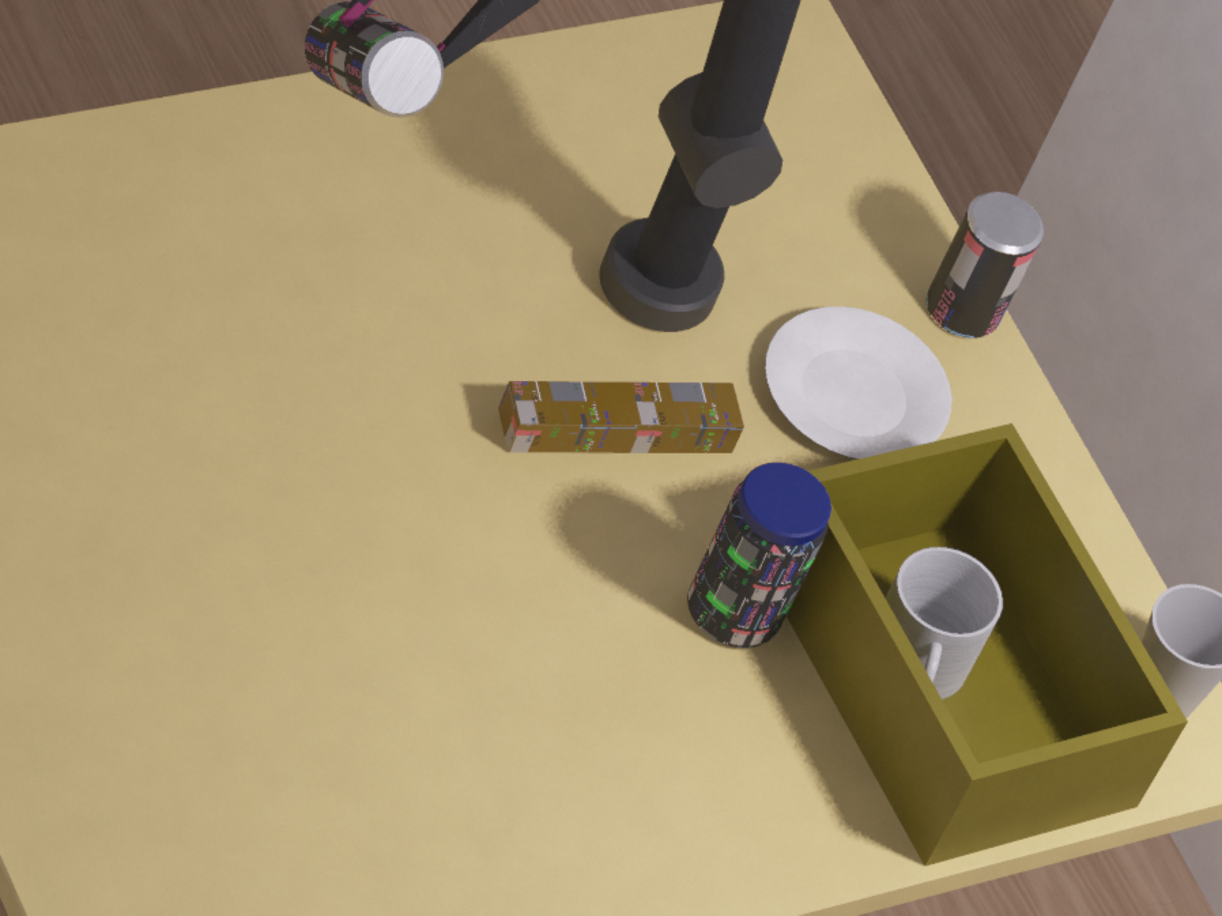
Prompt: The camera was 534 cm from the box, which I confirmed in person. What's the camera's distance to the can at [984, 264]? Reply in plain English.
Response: The distance from the camera to the can at [984, 264] is 550 cm.

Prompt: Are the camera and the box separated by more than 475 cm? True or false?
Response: true

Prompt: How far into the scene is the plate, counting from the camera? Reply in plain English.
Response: The plate sits 551 cm from the camera.

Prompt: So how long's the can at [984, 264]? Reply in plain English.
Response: The true length of the can at [984, 264], not its pixel size, is 15 cm.

